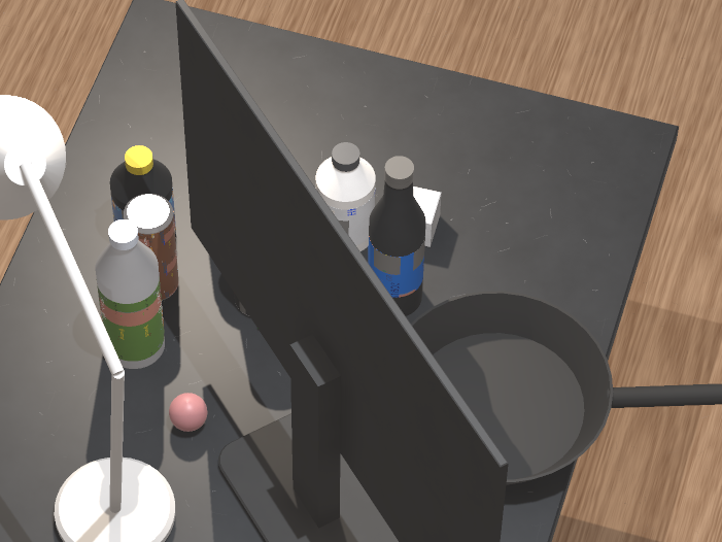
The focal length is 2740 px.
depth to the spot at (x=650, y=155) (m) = 3.12
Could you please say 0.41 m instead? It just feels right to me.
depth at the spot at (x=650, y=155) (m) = 3.12
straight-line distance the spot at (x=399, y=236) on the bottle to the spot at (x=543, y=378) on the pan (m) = 0.23
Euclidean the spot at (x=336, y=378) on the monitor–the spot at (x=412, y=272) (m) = 0.34
